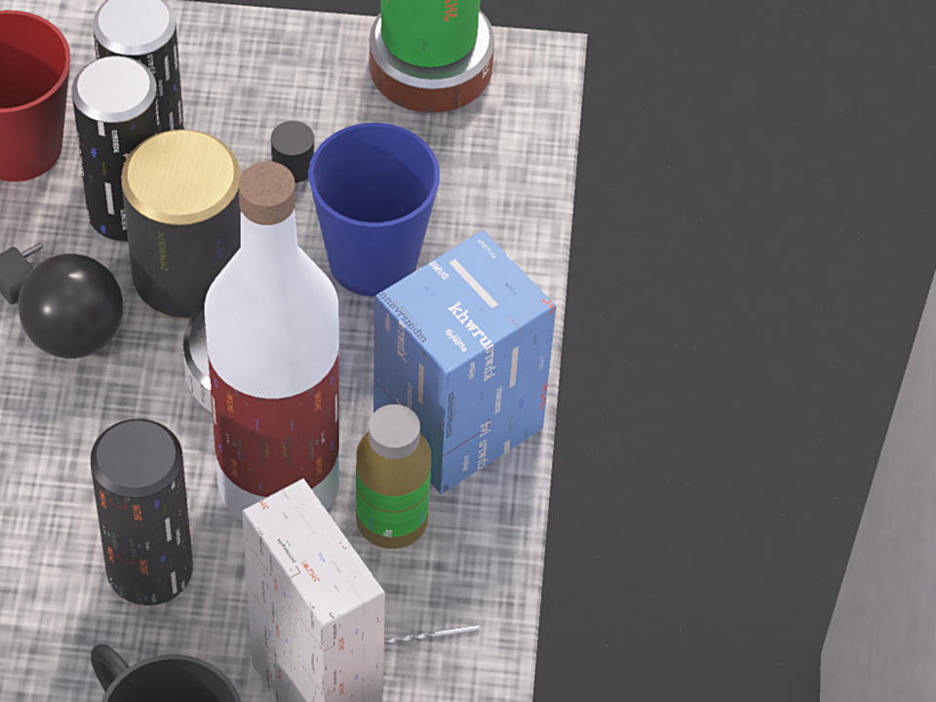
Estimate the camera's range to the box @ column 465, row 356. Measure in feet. 5.3
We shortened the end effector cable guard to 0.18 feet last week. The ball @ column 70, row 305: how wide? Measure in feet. 0.2
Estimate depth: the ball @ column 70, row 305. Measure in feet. 5.7
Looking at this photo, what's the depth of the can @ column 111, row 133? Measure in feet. 5.7
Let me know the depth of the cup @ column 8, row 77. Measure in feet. 6.1
